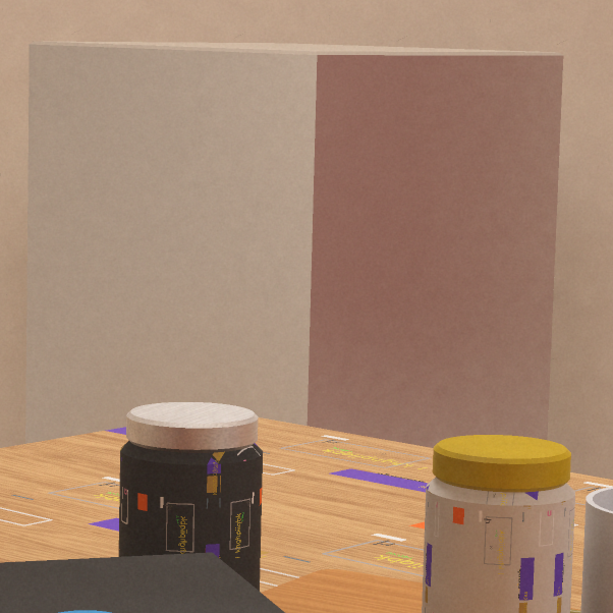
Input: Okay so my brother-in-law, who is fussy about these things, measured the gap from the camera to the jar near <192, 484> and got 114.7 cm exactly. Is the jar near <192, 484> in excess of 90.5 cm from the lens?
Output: yes
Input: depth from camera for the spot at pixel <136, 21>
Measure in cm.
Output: 348.6 cm
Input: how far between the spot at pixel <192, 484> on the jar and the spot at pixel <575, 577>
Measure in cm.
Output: 26.7 cm
